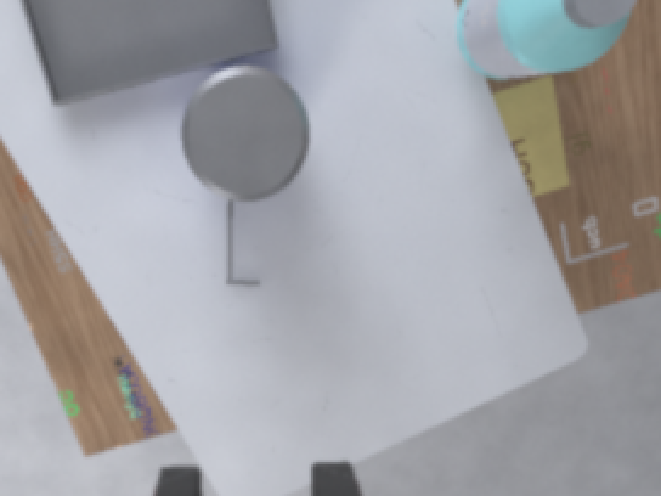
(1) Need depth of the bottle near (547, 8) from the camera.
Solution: 0.401 m.
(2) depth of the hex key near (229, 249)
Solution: The depth is 0.512 m.
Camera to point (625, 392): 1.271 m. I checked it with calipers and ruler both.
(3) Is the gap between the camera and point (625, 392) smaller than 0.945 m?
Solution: no
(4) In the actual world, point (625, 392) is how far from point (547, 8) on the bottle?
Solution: I get 1.018 m.
